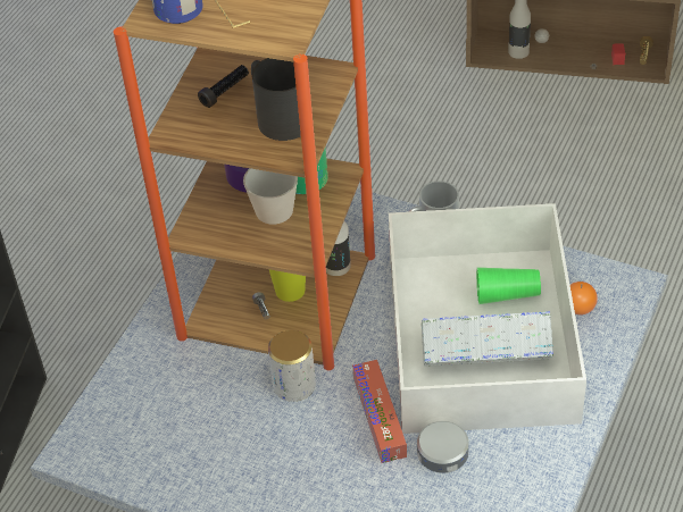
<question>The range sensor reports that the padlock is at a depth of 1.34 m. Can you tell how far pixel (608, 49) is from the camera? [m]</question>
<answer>4.4</answer>
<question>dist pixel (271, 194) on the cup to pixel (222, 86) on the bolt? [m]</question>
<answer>0.25</answer>
